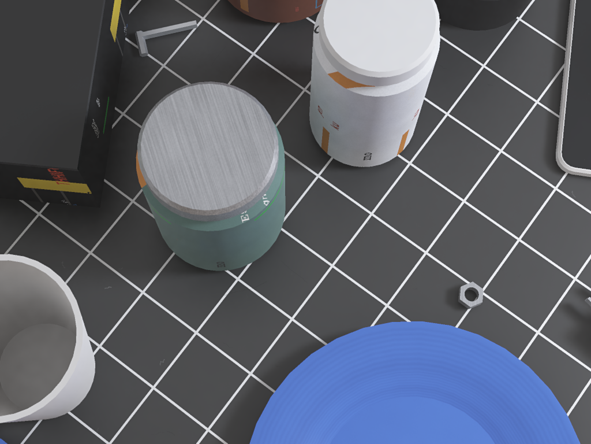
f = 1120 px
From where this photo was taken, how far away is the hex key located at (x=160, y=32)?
68.1 centimeters.

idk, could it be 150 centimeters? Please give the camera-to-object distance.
68.1 centimeters.

